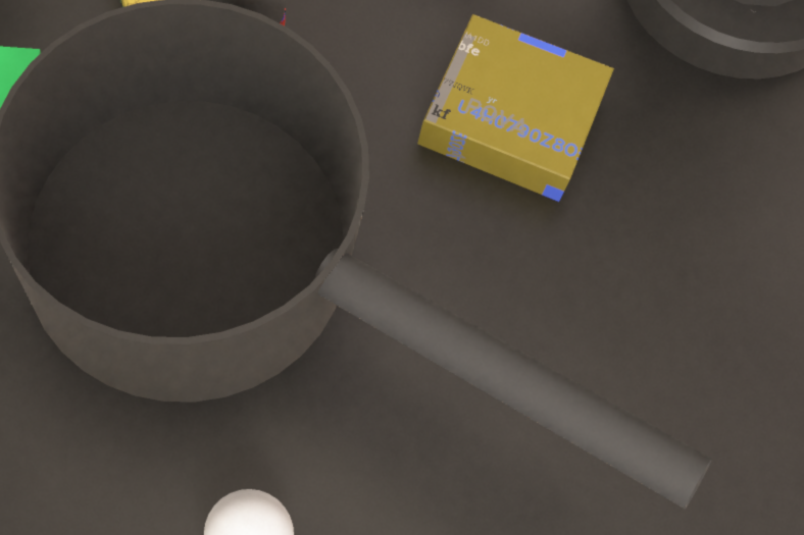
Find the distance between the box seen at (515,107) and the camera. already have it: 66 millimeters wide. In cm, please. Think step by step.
True size ≈ 6.6 cm, as given
Edge pixels: (443, 77), (586, 135)
Size in pixels = √((586 − 443)² + (135 − 77)²) = 154 px
Focal length ≈ 1350 px
Distance = focal length × true size / size in pixels = 1350 × 6.6 / 154 = 57.9 cm
